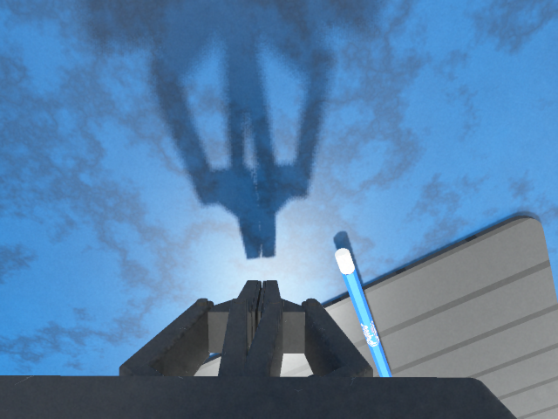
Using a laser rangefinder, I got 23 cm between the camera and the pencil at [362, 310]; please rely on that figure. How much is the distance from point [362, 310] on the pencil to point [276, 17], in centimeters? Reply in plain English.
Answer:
The direct distance between point [362, 310] on the pencil and point [276, 17] works out to 19.8 cm.
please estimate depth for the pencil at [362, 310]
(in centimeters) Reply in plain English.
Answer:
The pencil at [362, 310] sits 23 cm from the camera.
